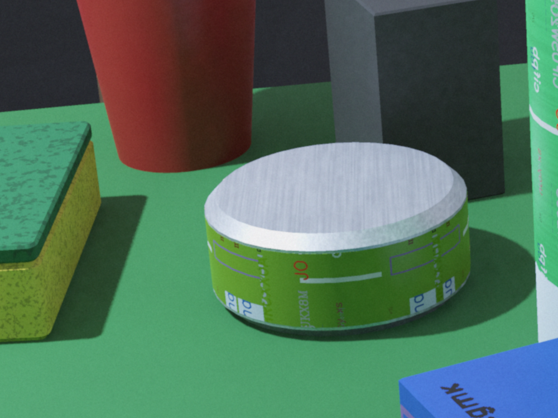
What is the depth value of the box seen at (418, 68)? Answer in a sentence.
The box seen at (418, 68) sits about 64.1 cm away.
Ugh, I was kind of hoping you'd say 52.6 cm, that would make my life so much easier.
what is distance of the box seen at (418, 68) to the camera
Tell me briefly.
Roughly 64.1 cm from the viewpoint.
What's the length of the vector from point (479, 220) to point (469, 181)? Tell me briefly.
Approximately 2 cm.
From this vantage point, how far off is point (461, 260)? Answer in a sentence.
The camera is 58.7 cm from point (461, 260).
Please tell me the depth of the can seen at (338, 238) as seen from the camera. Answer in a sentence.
Its depth is about 56 cm.
